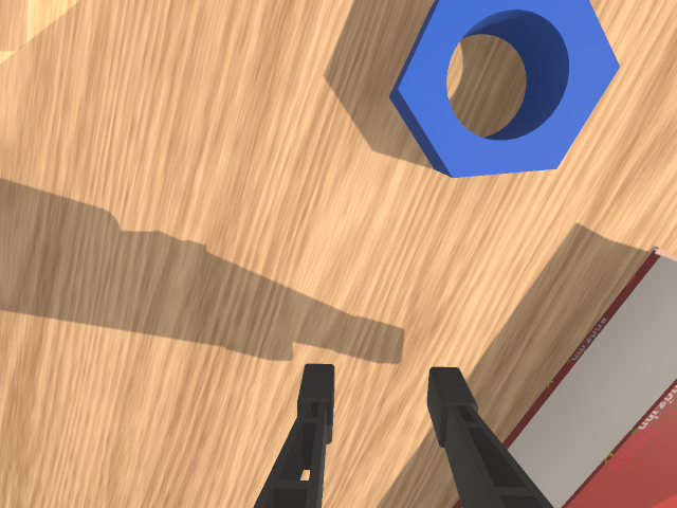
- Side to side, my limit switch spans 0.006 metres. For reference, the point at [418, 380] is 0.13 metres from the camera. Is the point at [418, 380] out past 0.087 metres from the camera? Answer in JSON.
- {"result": true}
